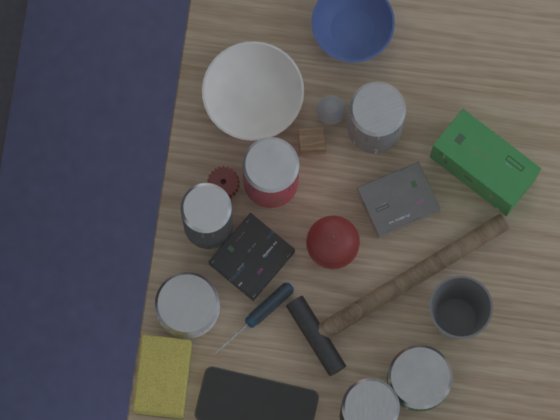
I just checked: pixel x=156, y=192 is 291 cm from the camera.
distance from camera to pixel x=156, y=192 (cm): 291
